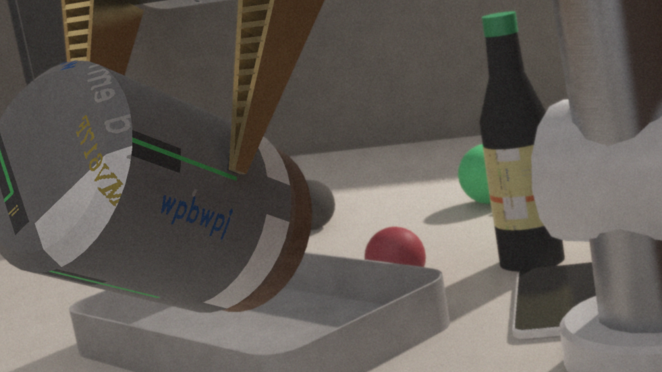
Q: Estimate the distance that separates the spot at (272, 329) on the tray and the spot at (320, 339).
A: 164 millimeters
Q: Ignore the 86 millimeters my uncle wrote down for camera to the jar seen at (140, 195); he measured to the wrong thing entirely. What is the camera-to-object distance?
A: 420 millimeters
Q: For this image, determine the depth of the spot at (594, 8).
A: 778 millimeters
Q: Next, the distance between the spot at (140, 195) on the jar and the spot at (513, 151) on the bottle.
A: 709 millimeters
